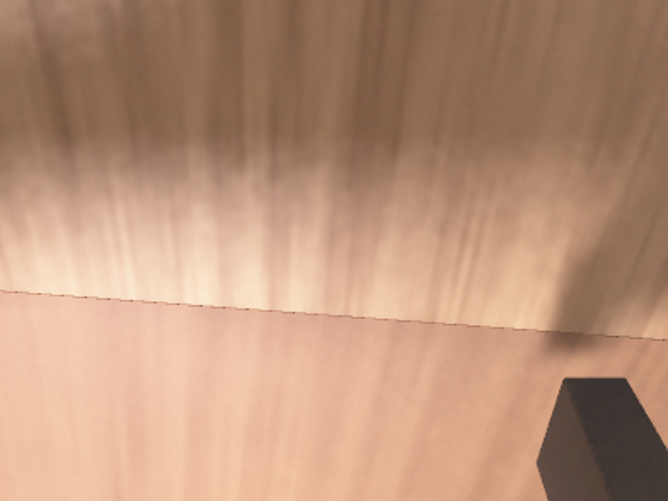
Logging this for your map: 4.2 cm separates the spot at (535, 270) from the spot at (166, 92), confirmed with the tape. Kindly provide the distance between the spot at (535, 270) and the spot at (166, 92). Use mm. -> 42
